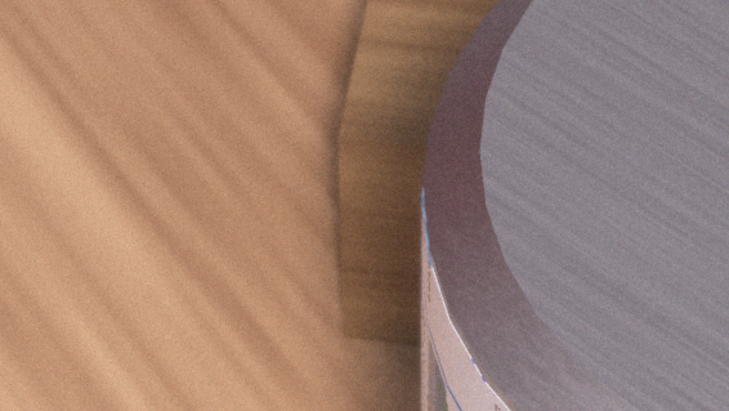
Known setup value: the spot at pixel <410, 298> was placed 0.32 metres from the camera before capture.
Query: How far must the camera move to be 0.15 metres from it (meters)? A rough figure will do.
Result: 0.17 metres
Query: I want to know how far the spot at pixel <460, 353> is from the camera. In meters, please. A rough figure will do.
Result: 0.2 metres
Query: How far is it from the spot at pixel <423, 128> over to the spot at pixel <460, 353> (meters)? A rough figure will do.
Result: 0.1 metres
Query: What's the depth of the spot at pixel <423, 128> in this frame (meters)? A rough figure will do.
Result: 0.3 metres
